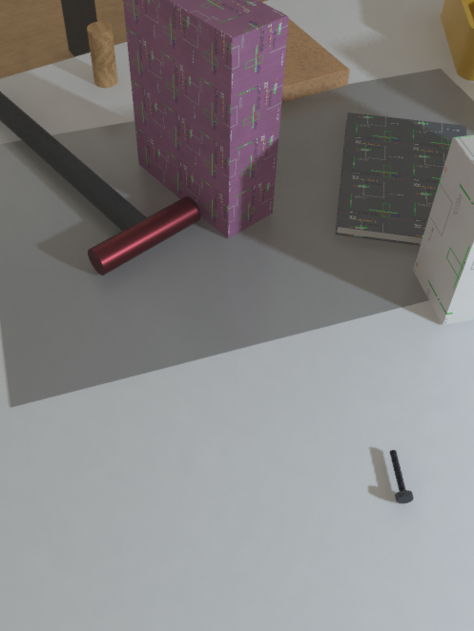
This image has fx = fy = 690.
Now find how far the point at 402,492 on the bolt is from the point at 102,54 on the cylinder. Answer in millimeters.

581 mm

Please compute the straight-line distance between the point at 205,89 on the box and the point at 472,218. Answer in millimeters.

234 mm

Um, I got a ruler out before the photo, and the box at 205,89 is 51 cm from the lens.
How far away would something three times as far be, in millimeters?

1530 mm

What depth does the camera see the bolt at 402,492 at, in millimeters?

449 mm

